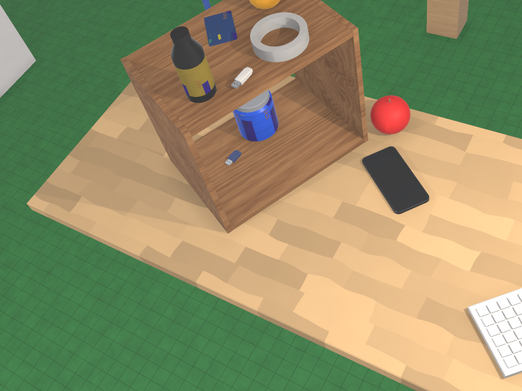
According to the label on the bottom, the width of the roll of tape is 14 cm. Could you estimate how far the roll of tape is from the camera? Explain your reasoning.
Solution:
Actual size = 14.0 cm (as stated)
Edges: (251, 44), (308, 30)
Size in the image = sqrt((308 - 251)^2 + (44 - 30)^2) = 59 px
Focal length ≈ 640 px
Distance = focal length * actual size / size in the image = 640 * 14.0 / 59 = 151.9 cm
